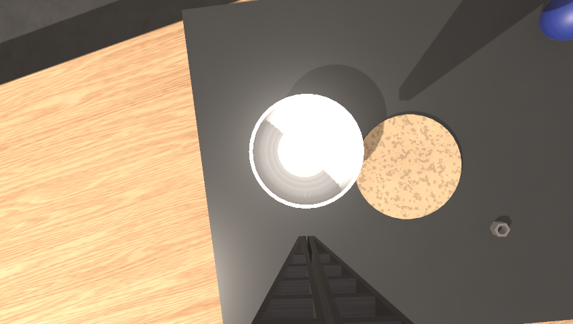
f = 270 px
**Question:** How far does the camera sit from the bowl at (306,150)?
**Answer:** approx. 256 mm

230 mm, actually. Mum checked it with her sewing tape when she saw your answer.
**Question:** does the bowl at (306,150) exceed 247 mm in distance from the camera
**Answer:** nope

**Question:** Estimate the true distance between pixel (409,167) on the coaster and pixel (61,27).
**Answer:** approx. 1133 mm

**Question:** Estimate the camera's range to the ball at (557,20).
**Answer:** approx. 198 mm

